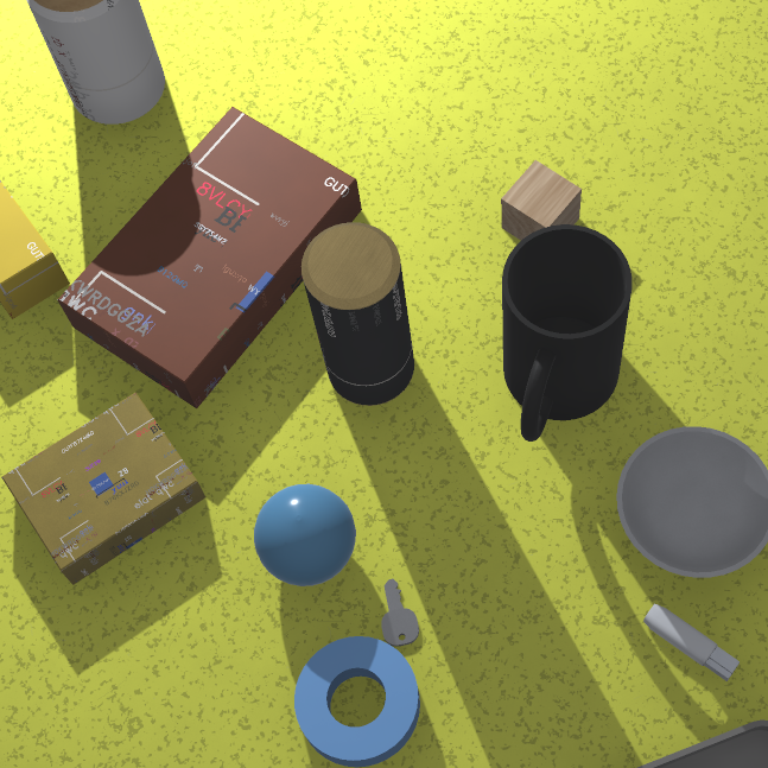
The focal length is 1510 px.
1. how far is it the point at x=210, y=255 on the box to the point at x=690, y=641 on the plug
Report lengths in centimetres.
Approximately 36.4 cm.
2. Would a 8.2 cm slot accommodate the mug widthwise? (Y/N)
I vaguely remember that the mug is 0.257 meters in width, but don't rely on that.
Y.
